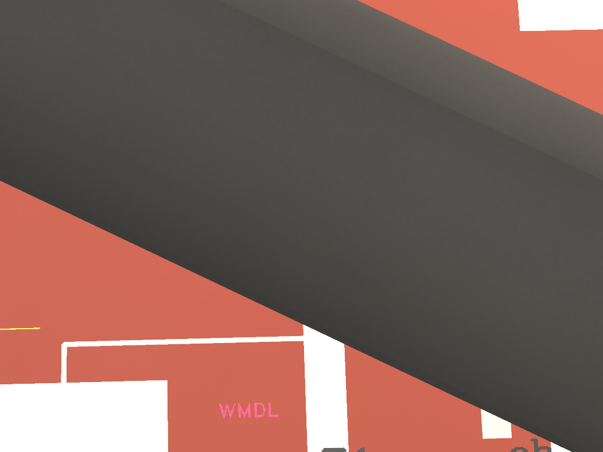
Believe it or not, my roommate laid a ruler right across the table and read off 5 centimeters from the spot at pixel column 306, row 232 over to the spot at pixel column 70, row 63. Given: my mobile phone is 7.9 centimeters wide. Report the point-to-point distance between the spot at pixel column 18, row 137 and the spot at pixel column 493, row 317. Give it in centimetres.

about 8.9 cm

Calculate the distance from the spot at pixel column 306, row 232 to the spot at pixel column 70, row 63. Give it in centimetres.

5 cm

